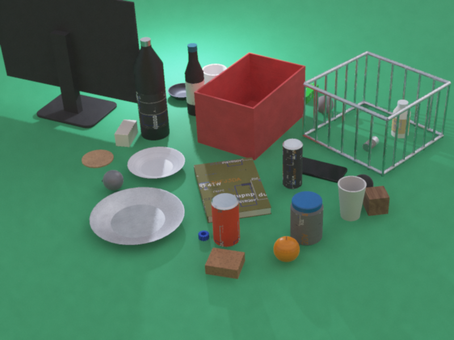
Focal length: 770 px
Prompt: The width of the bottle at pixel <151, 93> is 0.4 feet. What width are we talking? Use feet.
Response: 0.4 feet

